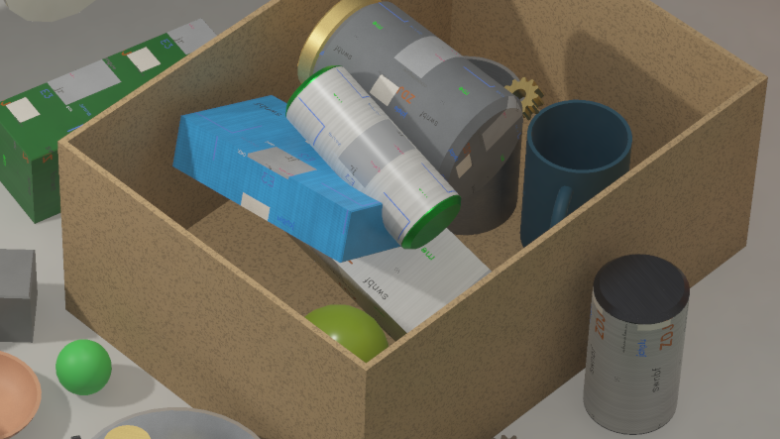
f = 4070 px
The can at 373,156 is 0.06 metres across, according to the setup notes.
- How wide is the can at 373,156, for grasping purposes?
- 0.06 metres
